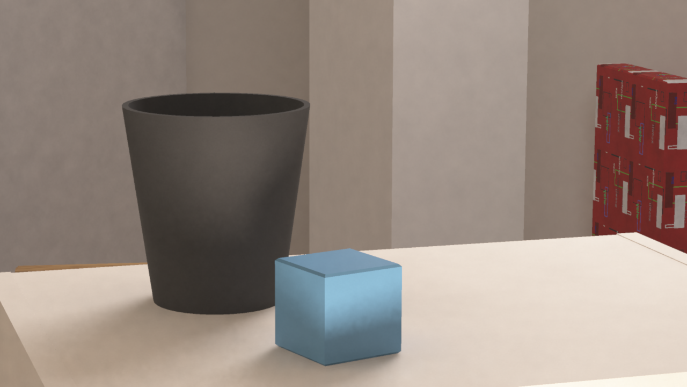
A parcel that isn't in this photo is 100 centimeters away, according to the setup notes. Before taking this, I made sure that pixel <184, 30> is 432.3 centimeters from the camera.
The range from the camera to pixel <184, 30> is 432.3 centimeters.
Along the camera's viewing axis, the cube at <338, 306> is 66.6 centimeters out.
